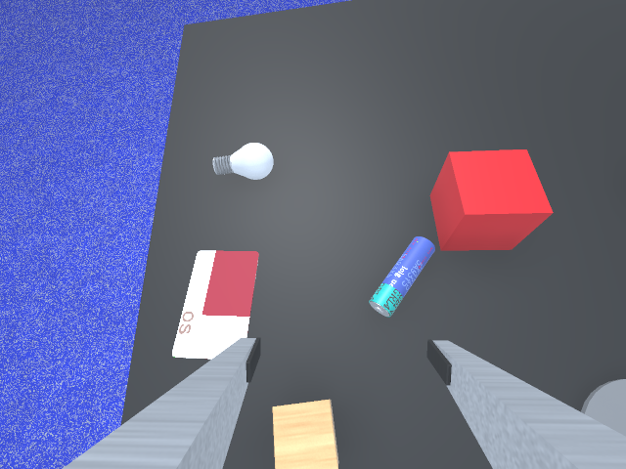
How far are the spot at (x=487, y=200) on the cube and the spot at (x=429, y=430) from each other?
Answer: About 0.152 m.
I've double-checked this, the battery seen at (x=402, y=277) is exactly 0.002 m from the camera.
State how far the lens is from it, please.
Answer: 0.002 m can't be right. It looks like about 0.222 m.
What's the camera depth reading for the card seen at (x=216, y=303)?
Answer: About 0.241 m.
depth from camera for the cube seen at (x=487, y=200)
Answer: About 0.205 m.
